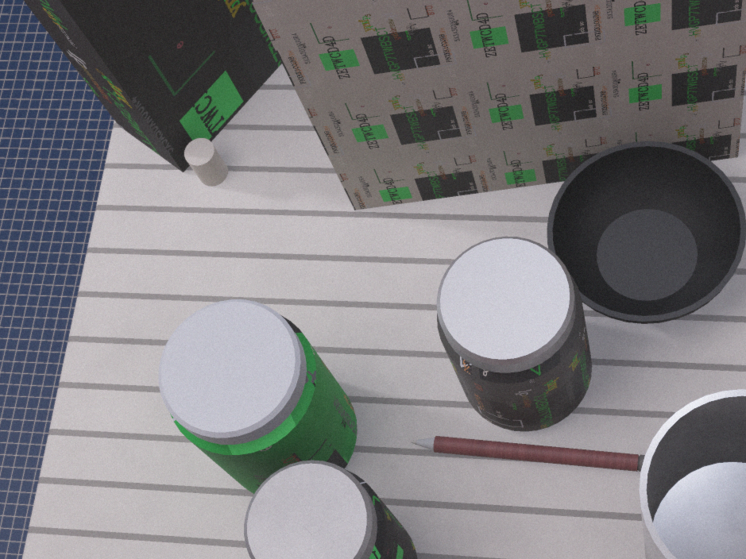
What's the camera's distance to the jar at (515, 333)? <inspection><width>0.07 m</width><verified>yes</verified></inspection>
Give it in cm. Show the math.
True size = 7.0 cm (your figure)
Edges: (451, 362), (582, 303)
Size in the image = √((582 − 451)² + (362 − 303)²) = 144 px
Focal length ≈ 1380 px
Distance = focal length × true size / size in the image = 1380 × 7.0 / 144 = 67.1 cm
